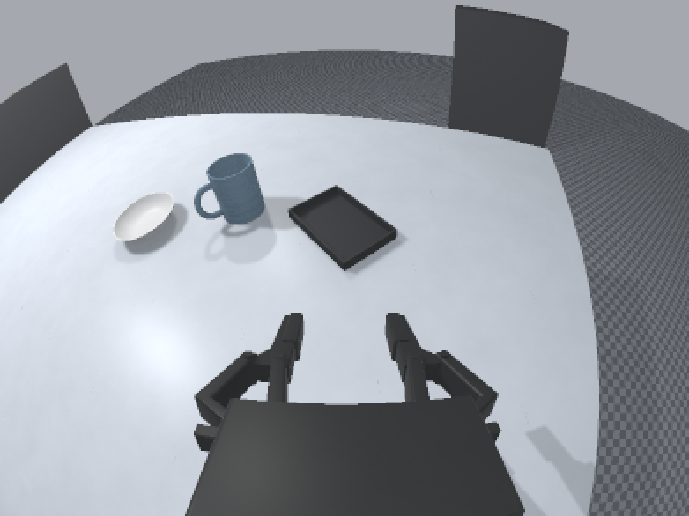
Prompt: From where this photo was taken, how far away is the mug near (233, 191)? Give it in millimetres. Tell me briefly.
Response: The mug near (233, 191) sits 412 mm from the camera.

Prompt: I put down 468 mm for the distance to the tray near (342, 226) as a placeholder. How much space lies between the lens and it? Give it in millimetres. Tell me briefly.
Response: The range from the camera to the tray near (342, 226) is 437 mm.

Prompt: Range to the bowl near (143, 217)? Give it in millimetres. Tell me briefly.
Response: The camera is separated from the bowl near (143, 217) by 490 mm.

